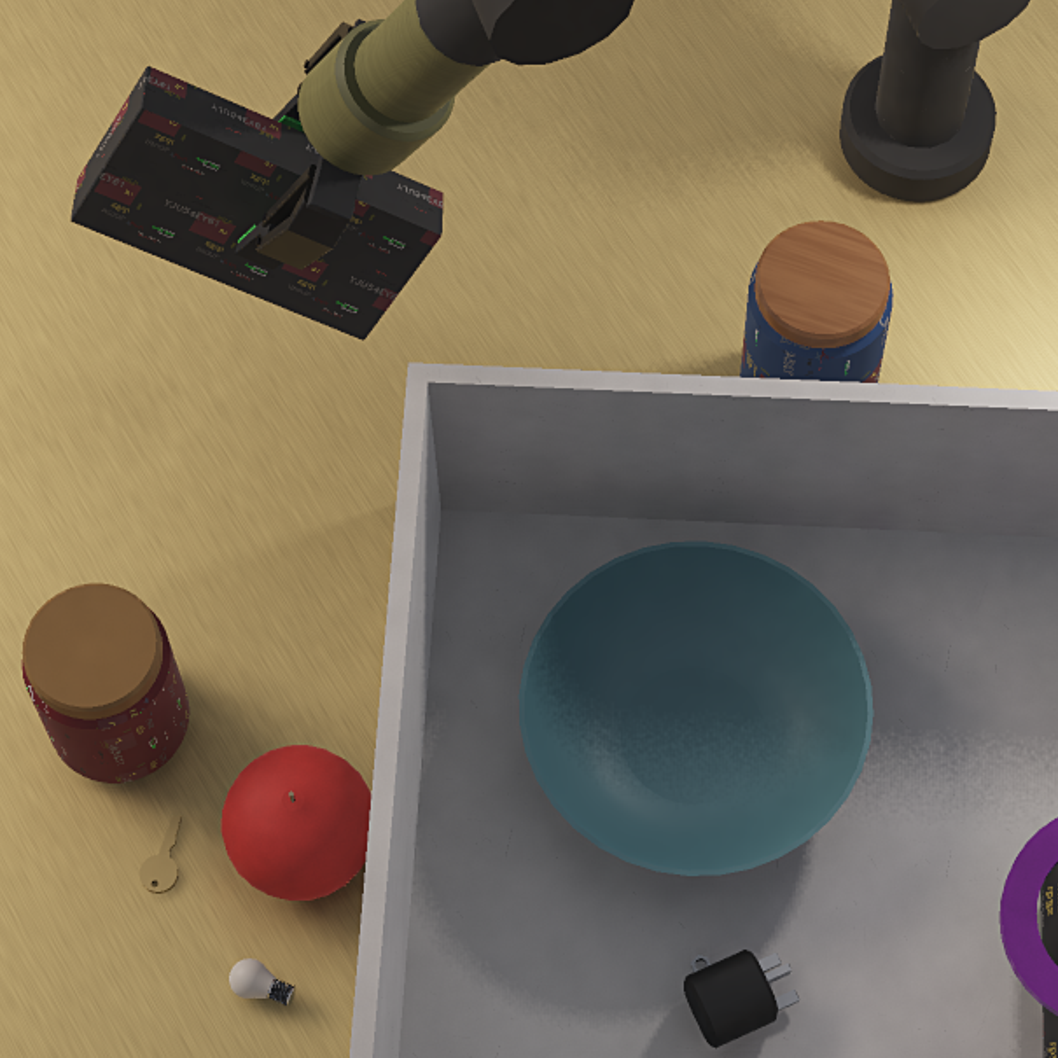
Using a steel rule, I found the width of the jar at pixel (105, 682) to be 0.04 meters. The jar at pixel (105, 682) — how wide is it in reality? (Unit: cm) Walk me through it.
Real span = 4.0 cm (from the question)
No estimate is needed, so the answer is 4.0 cm.
